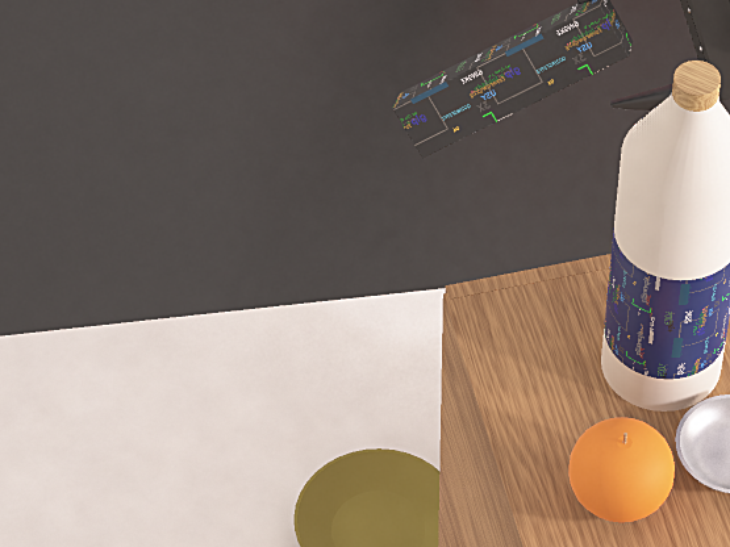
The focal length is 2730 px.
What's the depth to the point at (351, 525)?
2.42 metres
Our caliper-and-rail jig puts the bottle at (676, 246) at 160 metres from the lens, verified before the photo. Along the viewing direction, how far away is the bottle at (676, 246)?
That 160 metres doesn't fit this picture. I'd estimate 1.83 metres.
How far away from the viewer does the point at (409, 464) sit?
2.44 metres
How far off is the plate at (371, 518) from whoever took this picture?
2.42 metres
